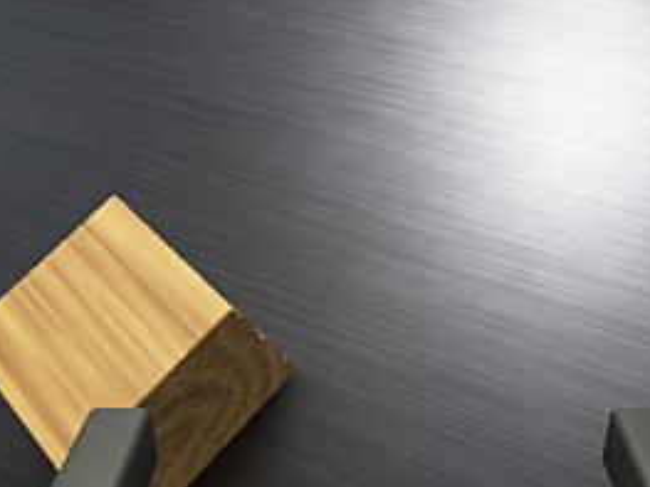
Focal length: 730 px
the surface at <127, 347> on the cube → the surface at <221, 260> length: 0.05 m.
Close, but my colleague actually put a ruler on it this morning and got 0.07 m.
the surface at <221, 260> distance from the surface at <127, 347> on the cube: 0.07 m.
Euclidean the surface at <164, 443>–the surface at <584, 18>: 0.2 m.
